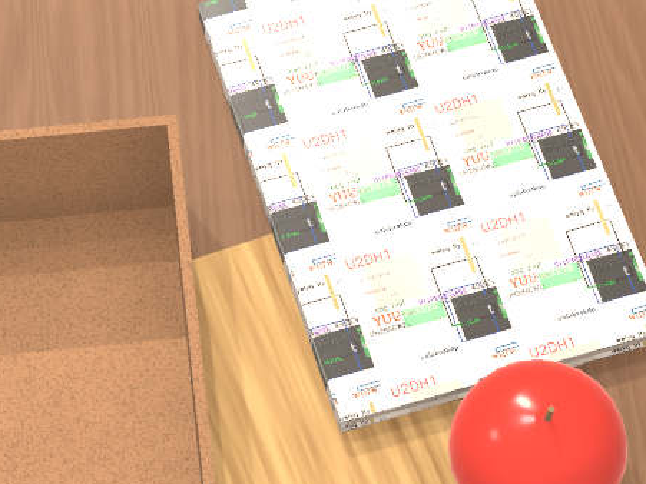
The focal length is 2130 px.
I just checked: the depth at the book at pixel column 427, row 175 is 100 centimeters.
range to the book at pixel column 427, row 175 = 100 centimeters
